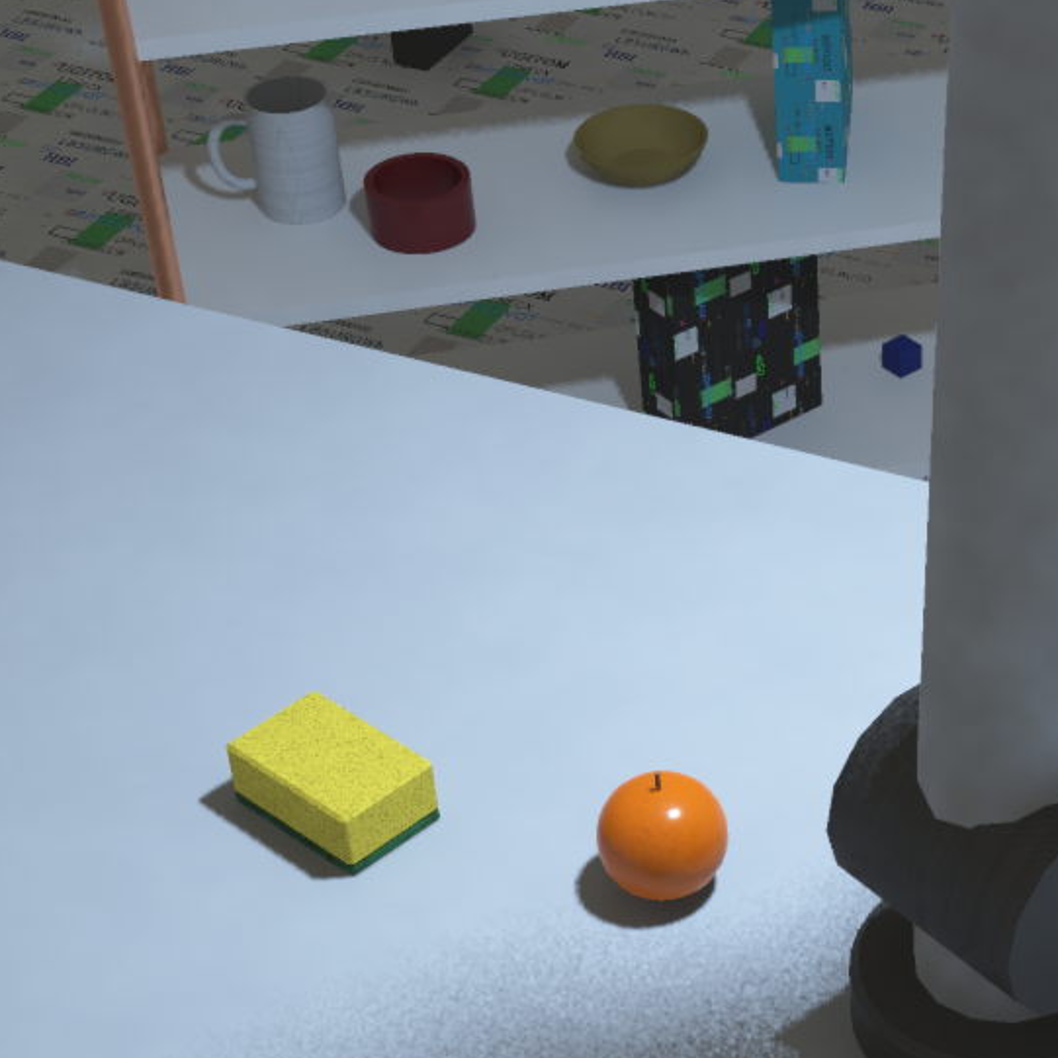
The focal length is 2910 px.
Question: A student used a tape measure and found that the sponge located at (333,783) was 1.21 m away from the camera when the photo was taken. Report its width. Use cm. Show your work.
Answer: Distance from the camera ≈ 121.0 cm, as given
Edges: (296, 837), (369, 726)
Size in pixels = sqrt((369 - 296)^2 + (837 - 726)^2) = 133 px
True size = distance from the camera * size in pixels / focal length = 121.0 * 133 / 2910 = 5.5 cm
